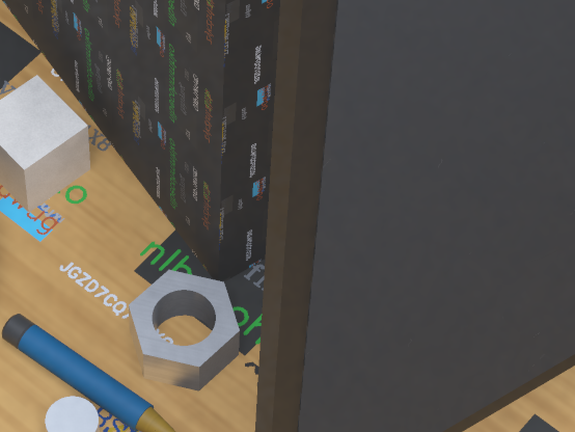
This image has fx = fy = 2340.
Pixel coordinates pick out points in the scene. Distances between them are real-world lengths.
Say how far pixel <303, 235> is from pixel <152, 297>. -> Approximately 34.2cm.
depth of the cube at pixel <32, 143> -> Approximately 93.1cm.
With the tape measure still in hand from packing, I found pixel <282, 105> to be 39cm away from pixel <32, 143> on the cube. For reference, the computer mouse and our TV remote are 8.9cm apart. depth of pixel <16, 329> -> Approximately 85.4cm.
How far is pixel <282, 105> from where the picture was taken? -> Approximately 49.5cm.
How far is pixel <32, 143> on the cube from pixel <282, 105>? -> 39cm.
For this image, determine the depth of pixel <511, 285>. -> Approximately 63.6cm.
